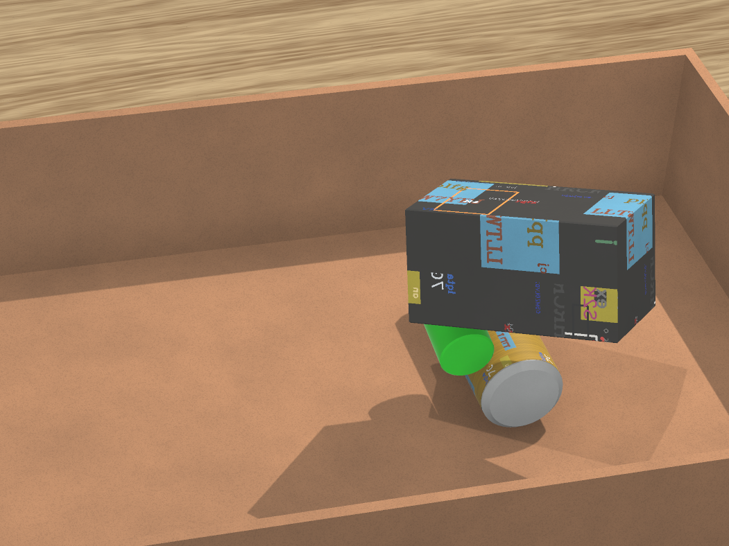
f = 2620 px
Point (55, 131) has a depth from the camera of 1.7 meters.
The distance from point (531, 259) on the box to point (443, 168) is 0.3 meters.
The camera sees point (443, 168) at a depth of 1.8 meters.
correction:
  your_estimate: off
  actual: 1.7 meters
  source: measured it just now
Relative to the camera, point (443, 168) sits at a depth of 1.7 meters.
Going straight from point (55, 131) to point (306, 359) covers 0.2 meters.
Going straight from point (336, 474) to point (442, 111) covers 0.3 meters.
